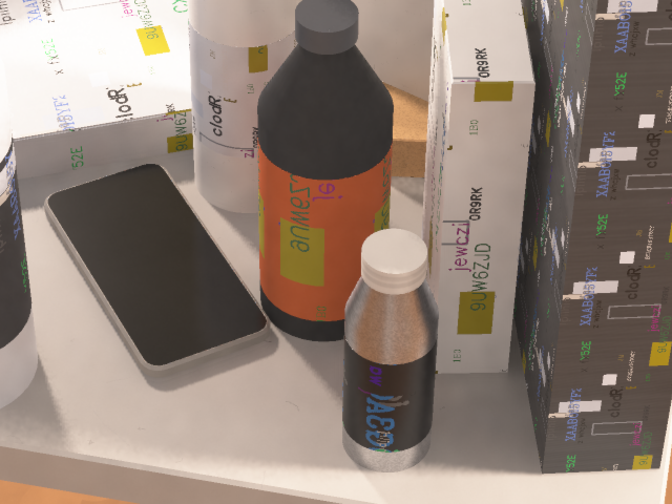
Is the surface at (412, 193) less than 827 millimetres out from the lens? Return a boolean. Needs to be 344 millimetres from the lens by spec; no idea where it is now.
False
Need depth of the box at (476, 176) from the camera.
1030 millimetres
